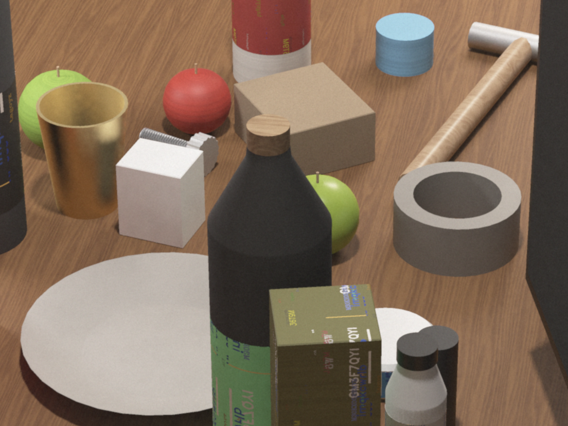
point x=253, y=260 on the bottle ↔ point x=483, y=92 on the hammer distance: 2.1 feet
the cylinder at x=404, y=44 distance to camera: 7.7 feet
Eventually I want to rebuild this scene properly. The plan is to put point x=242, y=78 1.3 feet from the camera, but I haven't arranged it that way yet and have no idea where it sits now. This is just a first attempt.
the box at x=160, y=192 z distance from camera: 6.8 feet
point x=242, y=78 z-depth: 7.7 feet
